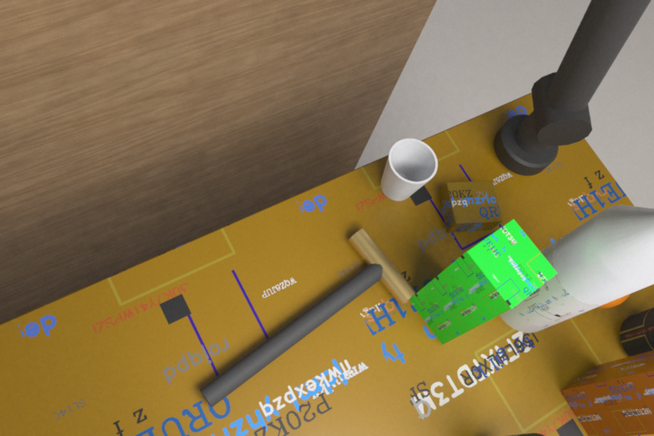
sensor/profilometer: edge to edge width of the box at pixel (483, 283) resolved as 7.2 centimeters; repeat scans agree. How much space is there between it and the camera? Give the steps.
Actual size = 7.2 cm (your figure)
Edge pixels: (459, 257), (503, 313)
Size in pixels = √((503 − 459)² + (313 − 257)²) = 71 px
Focal length ≈ 600 px
Distance from the camera = focal length × actual size / size in pixels = 600 × 7.2 / 71 = 60.8 cm
